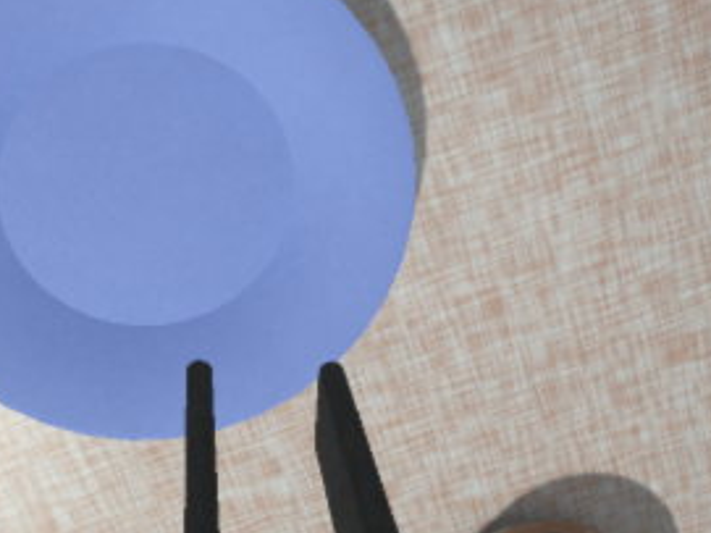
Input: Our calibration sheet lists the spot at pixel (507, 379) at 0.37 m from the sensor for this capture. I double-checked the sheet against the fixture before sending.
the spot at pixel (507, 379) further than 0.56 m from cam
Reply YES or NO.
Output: NO
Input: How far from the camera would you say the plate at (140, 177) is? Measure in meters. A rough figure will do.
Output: 0.3
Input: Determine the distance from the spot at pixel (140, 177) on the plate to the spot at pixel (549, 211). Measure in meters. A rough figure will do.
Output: 0.15
